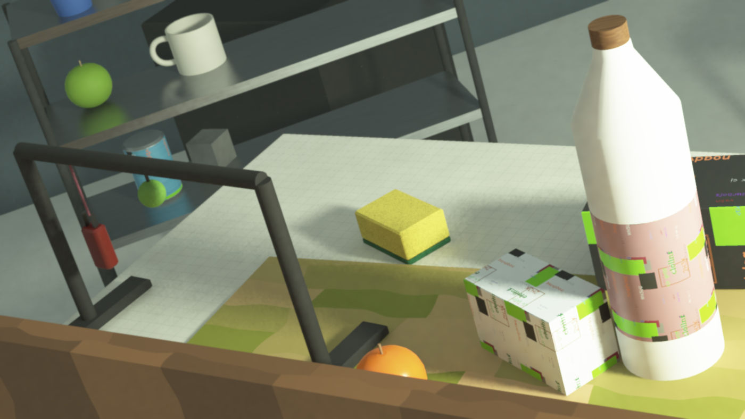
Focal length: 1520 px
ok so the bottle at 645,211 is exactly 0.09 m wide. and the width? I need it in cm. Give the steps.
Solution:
Actual size ≈ 9.0 cm (as stated)
Answer: 9.0 cm
